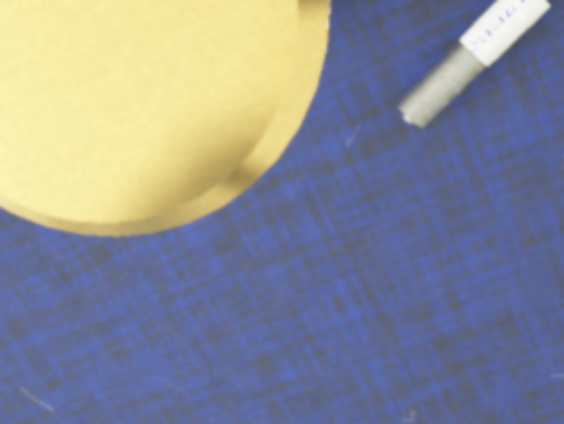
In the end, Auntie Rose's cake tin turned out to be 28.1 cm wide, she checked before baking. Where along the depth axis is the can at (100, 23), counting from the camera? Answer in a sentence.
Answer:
The can at (100, 23) sits 10.7 cm from the camera.
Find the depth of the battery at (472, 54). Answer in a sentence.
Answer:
The depth of the battery at (472, 54) is 21.9 cm.
